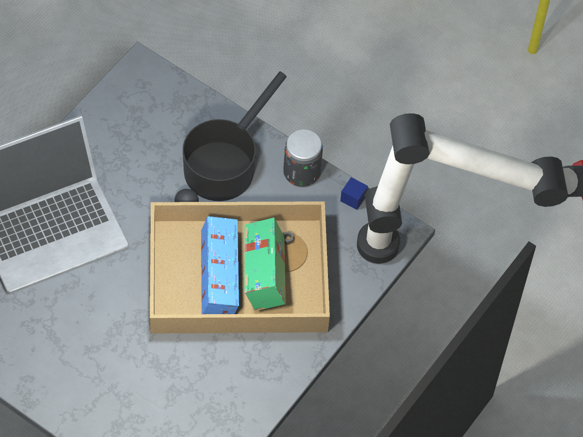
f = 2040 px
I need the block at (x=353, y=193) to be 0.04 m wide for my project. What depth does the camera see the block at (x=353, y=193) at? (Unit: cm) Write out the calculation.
Physical size ≈ 5.3 cm
Edge pixels: (343, 188), (364, 198)
Size in the image = sqrt((364 - 343)^2 + (198 - 188)^2) = 23 px
Distance from the camera = focal length * physical size / size in the image = 2040 * 5.3 / 23 = 470.1 cm
